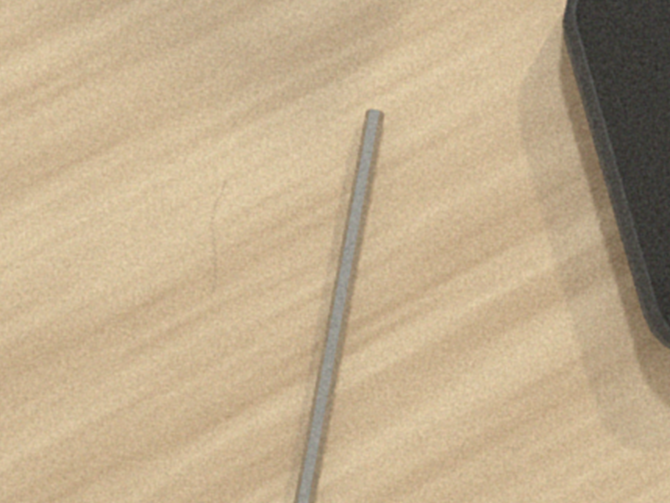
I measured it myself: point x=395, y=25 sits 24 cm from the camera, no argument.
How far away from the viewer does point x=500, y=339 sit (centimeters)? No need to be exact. 23
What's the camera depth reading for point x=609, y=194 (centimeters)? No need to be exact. 23
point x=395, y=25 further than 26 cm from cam no
